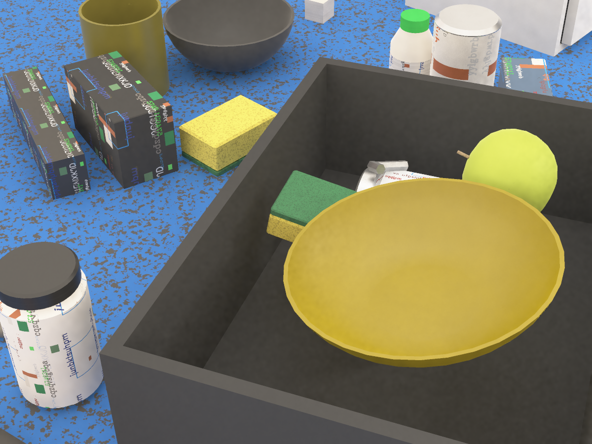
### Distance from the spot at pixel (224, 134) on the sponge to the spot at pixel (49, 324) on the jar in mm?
335 millimeters

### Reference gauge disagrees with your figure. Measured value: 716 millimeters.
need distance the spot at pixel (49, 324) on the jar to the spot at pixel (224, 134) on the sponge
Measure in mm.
716 millimeters

